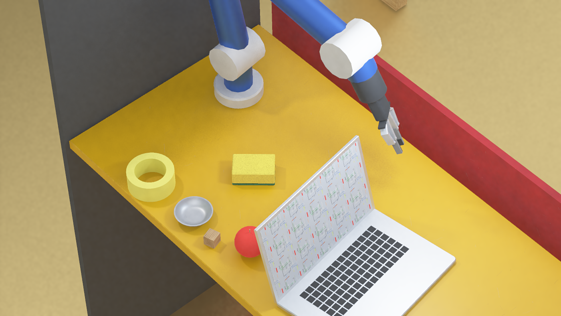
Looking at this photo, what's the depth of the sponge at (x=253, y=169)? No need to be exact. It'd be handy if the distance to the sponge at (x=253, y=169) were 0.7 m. ~4.2 m
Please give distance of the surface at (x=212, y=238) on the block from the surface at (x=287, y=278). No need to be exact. ~0.2 m
